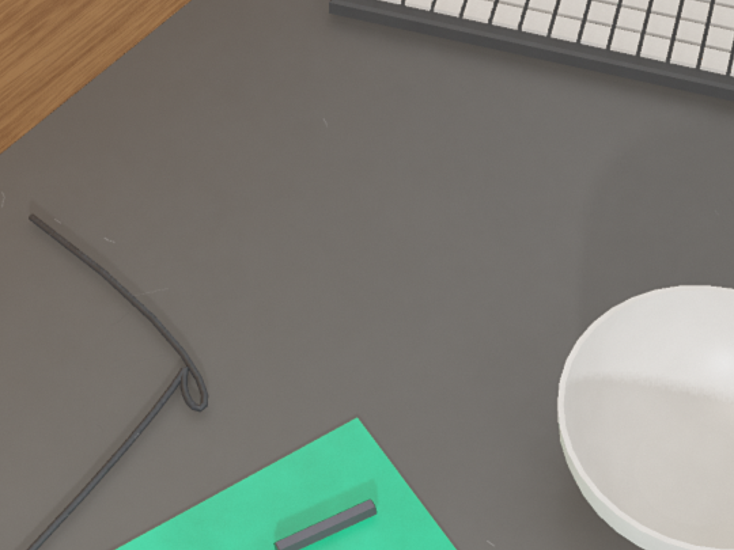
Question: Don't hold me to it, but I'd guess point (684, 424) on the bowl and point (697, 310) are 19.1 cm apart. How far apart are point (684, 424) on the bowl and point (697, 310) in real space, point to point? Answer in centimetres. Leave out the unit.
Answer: 6.4

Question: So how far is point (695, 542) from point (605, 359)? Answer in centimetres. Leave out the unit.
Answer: 10.9

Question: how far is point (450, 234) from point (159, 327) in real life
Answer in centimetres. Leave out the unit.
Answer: 18.3

